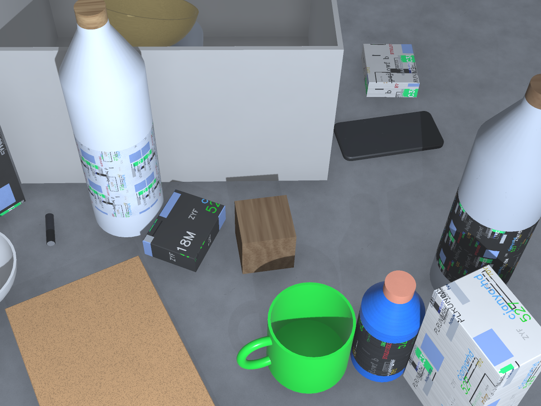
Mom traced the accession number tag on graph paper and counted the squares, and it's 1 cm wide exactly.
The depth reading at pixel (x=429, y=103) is 109 cm.
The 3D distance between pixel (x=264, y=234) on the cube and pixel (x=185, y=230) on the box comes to 11 cm.
